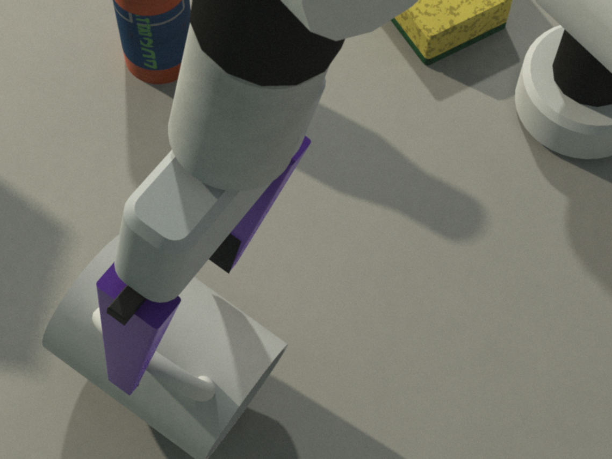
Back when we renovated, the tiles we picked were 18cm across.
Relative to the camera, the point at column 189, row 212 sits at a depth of 42cm.
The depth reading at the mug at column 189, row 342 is 58cm.
